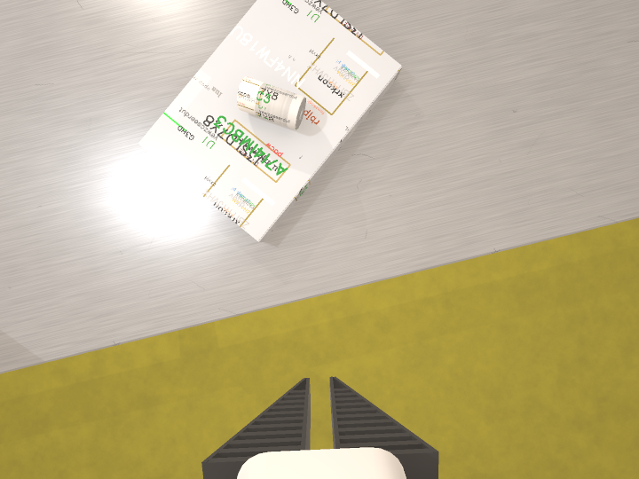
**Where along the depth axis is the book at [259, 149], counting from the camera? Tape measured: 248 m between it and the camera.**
Roughly 248 mm. The 248 m figure must have the wrong number or unit.

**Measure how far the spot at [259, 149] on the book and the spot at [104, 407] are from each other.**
~1098 mm

